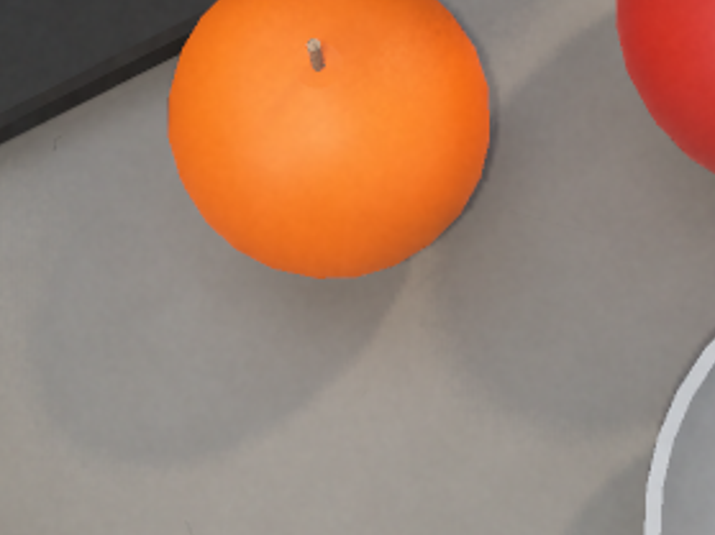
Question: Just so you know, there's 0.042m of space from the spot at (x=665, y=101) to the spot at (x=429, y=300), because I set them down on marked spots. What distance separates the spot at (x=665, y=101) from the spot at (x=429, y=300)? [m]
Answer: 0.042m

